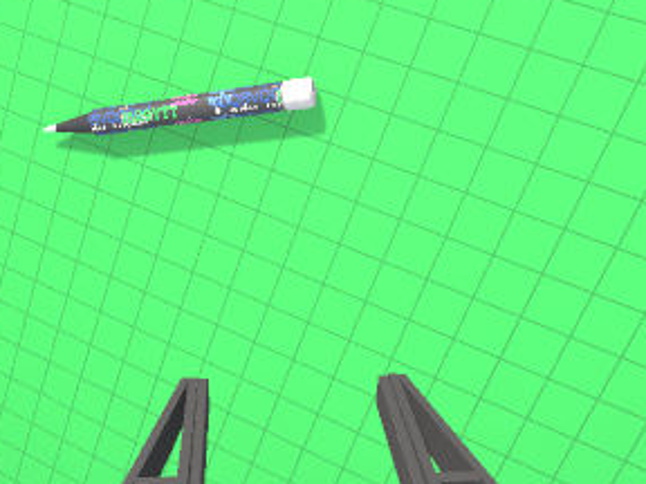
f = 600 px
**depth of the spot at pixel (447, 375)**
22.9 cm

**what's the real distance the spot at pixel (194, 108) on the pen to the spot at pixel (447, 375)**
13.5 cm

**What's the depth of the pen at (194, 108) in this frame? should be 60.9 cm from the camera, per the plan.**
21.3 cm

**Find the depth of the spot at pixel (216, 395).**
24.5 cm

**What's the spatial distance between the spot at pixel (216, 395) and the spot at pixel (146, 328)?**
4 cm

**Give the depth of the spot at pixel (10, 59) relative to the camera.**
23.1 cm

